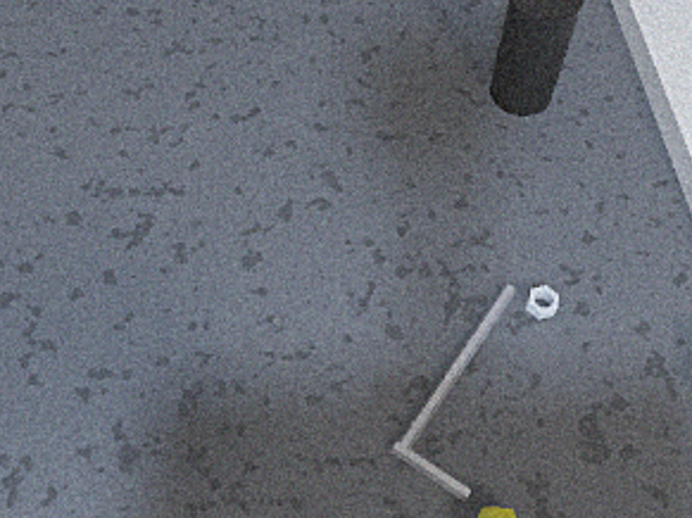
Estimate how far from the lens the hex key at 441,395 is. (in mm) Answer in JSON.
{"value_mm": 215}
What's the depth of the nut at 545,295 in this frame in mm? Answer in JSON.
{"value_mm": 234}
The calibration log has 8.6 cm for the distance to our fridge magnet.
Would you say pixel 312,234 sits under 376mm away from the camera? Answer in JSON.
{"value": true}
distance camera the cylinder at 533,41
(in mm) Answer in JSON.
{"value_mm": 247}
